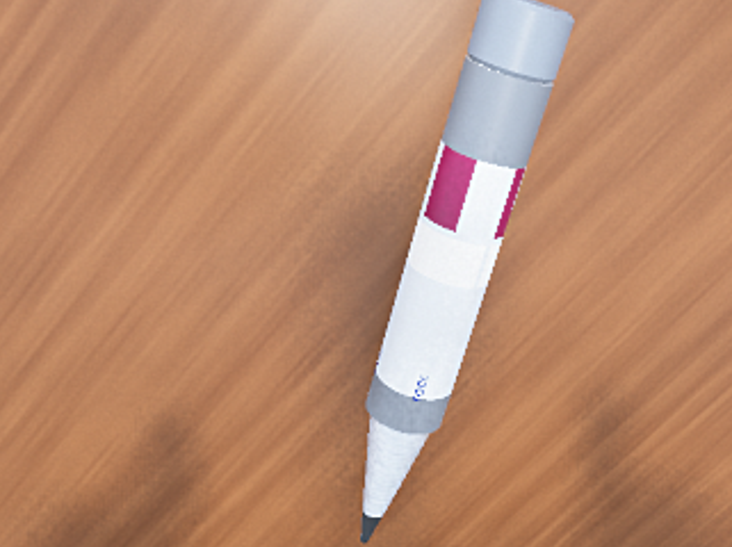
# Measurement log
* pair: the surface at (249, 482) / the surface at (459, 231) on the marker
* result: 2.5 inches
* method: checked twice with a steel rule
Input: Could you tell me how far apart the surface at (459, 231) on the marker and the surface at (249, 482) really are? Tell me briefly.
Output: 2.5 inches, as you mentioned.
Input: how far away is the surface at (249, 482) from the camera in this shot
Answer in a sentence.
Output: The depth is 6.2 inches.
